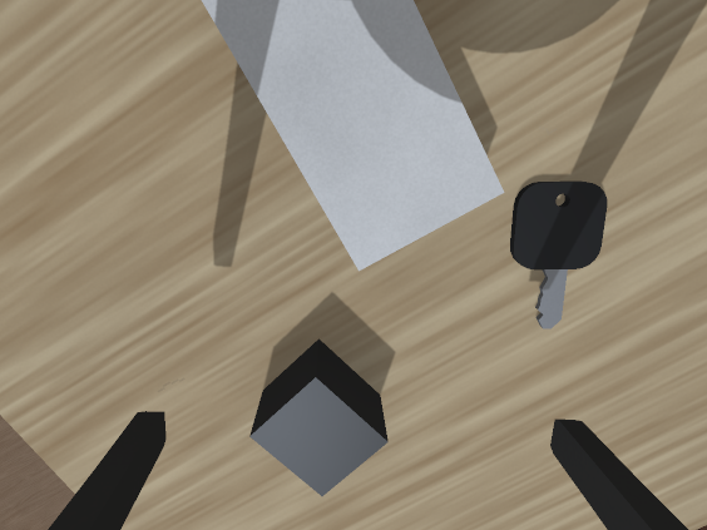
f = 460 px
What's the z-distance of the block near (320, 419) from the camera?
approximately 12.6 centimeters

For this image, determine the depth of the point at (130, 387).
approximately 14.8 centimeters

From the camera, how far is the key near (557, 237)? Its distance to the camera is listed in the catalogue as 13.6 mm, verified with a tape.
Roughly 13.6 centimeters. The 13.6 mm figure must have the wrong number or unit.

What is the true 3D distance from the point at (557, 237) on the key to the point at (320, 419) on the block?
approximately 8.5 centimeters

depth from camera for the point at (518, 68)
approximately 12.5 centimeters

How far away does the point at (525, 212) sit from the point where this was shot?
approximately 13.4 centimeters

